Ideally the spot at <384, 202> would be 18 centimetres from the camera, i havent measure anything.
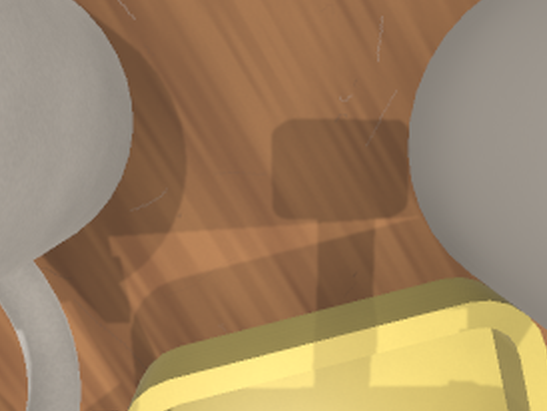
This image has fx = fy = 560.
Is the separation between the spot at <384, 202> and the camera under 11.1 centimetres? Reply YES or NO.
NO
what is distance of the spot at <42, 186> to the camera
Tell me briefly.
About 8.5 centimetres.
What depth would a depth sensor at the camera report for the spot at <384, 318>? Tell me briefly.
Roughly 13.2 centimetres from the viewpoint.
